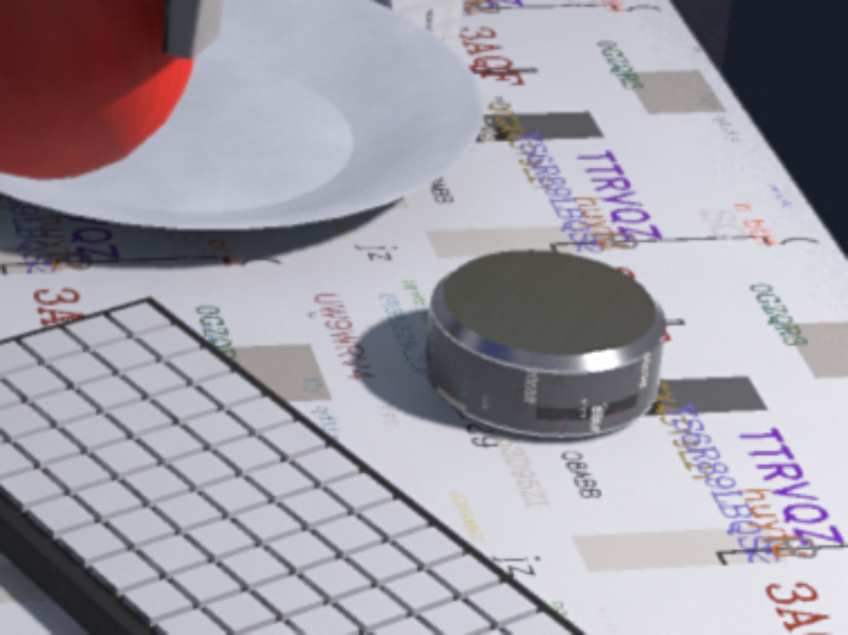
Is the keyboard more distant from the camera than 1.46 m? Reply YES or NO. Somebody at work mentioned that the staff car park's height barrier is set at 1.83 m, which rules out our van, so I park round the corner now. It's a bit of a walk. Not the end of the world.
NO
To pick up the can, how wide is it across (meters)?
0.08 m
